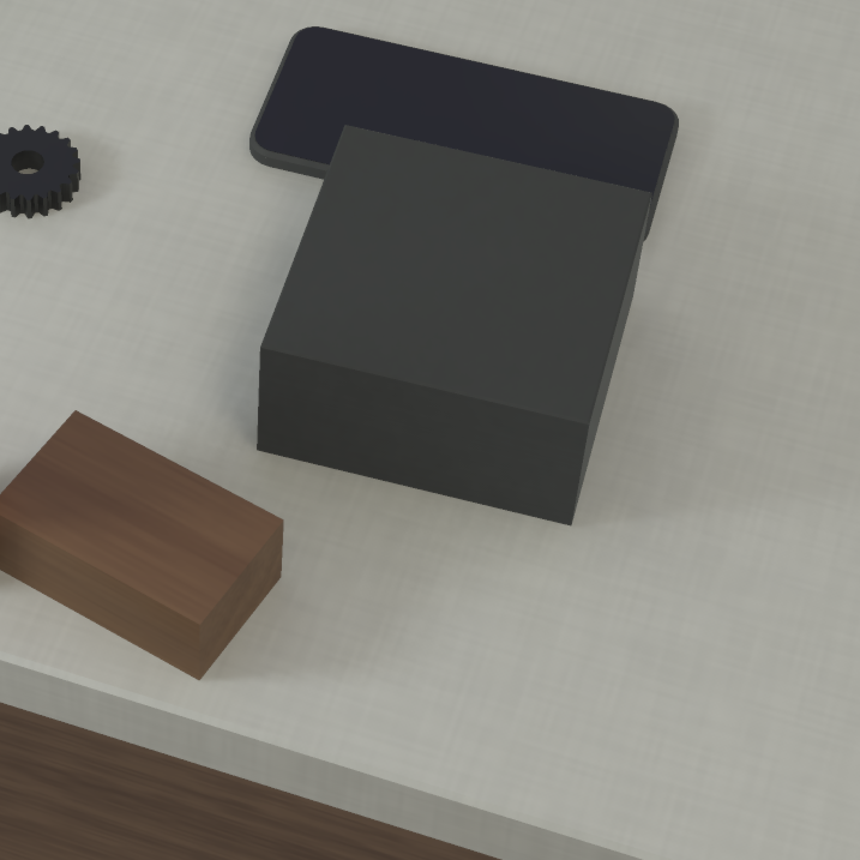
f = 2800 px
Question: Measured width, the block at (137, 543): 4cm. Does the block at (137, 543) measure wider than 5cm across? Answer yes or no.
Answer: No

